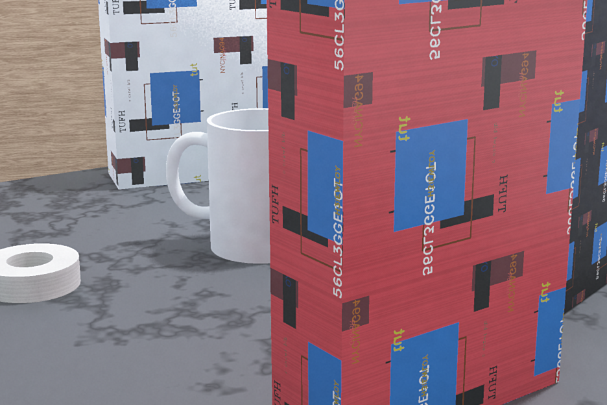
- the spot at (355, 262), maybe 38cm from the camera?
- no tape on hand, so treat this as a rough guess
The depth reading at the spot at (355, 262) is 46.4cm.
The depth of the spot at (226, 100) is 96.1cm.
